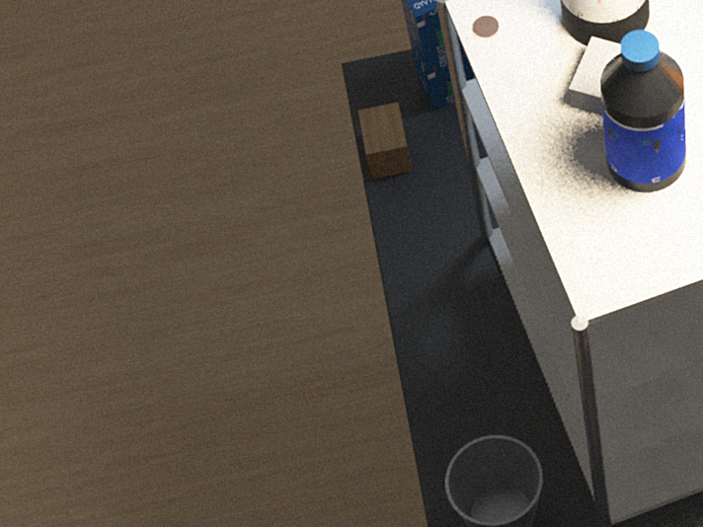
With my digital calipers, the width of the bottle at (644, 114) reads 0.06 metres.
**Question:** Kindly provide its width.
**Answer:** 0.06 metres

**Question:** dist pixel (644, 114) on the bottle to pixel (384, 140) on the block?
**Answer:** 0.59 metres

